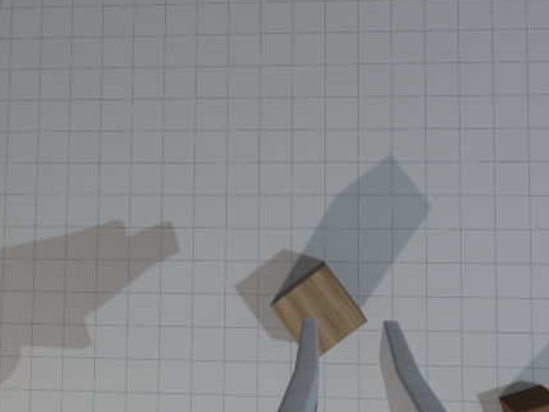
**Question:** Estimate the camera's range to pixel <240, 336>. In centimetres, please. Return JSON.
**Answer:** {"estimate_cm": 29}

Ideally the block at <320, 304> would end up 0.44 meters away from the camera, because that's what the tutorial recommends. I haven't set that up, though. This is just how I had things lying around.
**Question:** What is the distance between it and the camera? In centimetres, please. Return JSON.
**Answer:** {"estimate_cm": 24.9}

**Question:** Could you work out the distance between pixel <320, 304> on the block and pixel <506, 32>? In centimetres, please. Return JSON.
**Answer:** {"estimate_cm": 20.8}

